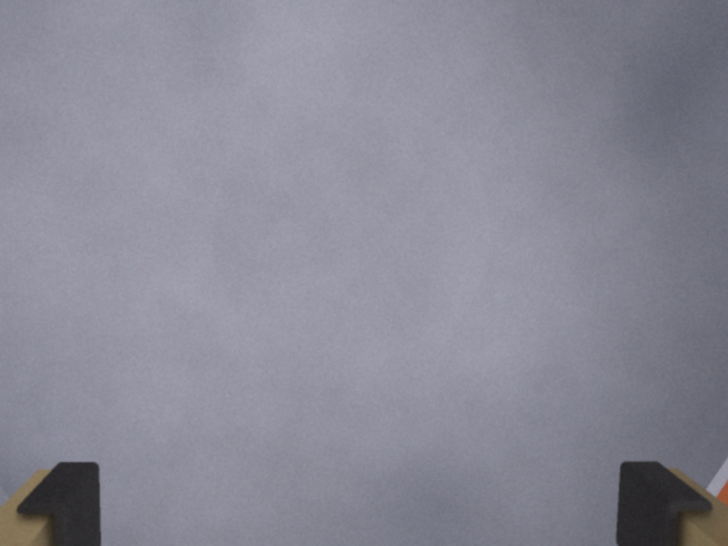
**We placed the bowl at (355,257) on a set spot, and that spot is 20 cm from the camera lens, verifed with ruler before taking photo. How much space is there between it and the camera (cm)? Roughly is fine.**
The camera sees the bowl at (355,257) at a depth of 20 cm.

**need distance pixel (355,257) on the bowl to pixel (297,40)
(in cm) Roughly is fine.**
Pixel (355,257) on the bowl and pixel (297,40) are 6 cm apart.

